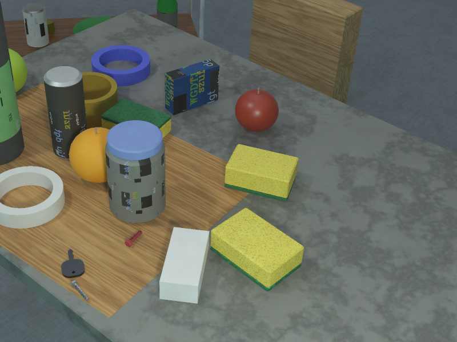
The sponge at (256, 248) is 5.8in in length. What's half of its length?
2.9in

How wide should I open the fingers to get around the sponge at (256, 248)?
3.9in

